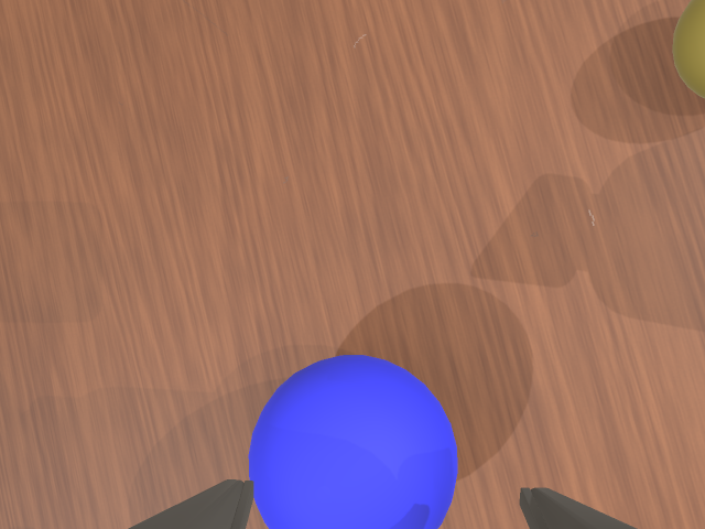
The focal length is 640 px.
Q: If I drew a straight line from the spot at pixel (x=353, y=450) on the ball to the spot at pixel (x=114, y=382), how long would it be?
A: 13.4 centimeters
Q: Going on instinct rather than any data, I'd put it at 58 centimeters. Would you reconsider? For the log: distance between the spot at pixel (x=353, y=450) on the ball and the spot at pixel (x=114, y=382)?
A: That's roughly 13.4 centimeters.
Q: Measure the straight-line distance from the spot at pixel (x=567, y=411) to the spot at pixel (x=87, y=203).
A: About 20.8 centimeters apart.
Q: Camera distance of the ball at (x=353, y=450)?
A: The camera is 17.5 centimeters from the ball at (x=353, y=450).
